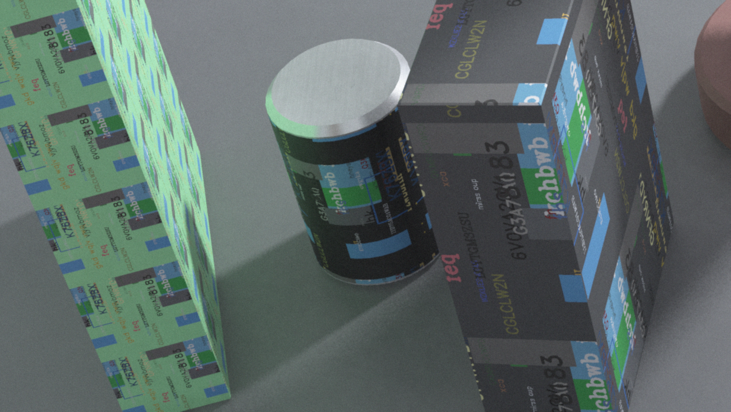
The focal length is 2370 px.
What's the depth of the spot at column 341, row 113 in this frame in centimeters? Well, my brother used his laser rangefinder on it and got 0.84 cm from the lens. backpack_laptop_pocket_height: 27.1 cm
0.84 cm can't be right. It looks like about 115.6 cm.
